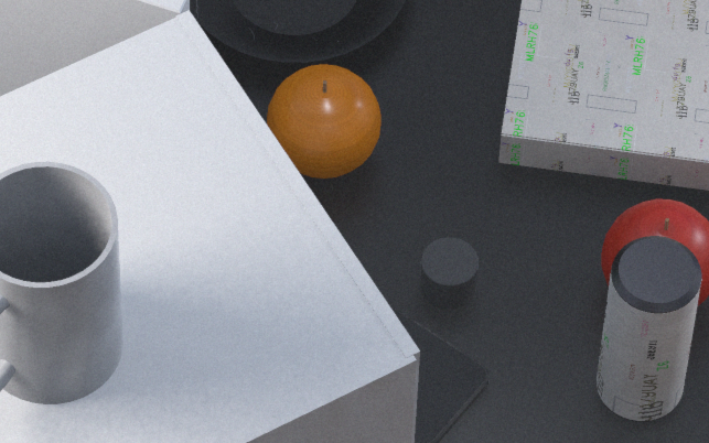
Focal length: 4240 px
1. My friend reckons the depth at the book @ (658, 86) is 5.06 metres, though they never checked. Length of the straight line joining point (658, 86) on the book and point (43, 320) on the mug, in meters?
0.67
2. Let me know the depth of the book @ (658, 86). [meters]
2.67
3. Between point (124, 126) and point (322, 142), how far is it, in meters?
0.35
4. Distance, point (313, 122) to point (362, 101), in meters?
0.03
